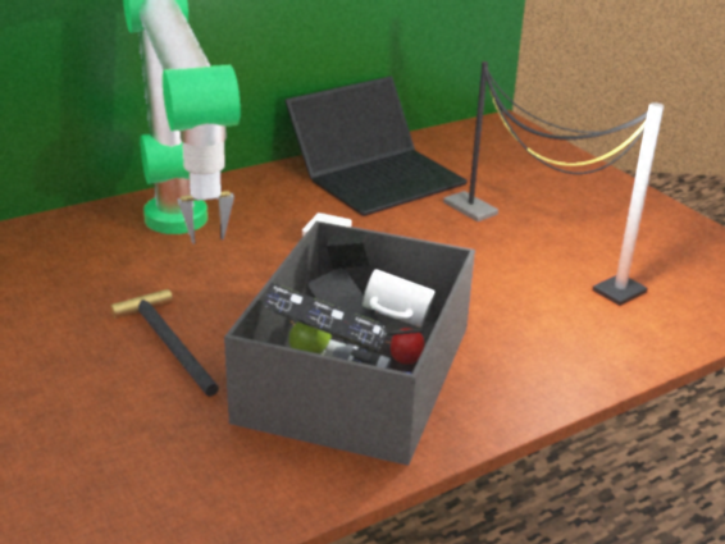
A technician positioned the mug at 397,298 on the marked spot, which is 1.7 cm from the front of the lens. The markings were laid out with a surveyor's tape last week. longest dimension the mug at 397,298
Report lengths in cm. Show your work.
1.7 cm can't be right, so I'll go by the picture.
Distance from the camera ≈ 168.6 cm
Endpoints: (368, 288), (428, 309)
Size in pixels = √((428 − 368)² + (309 − 288)²) = 64 px
Focal length ≈ 1000 px
Physical size = distance from the camera × size in pixels / focal length = 168.6 × 64 / 1000 = 10.8 cm
